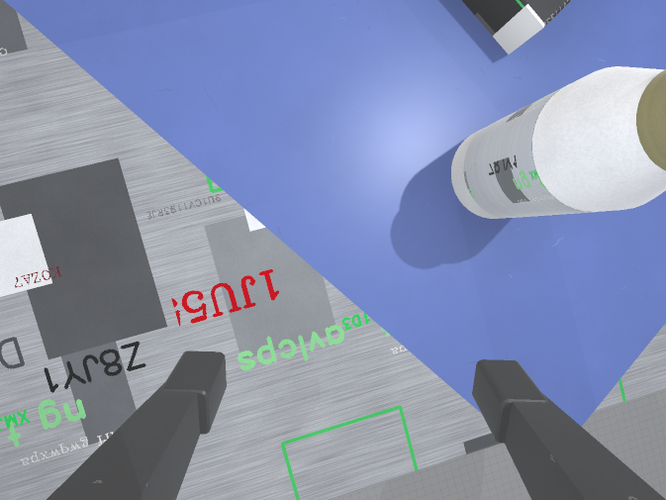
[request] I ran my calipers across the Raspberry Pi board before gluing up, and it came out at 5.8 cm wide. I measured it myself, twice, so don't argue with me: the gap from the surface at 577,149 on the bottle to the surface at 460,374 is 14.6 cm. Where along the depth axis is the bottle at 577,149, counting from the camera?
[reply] 14.7 cm.
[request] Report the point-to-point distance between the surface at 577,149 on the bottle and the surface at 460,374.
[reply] 14.6 cm.
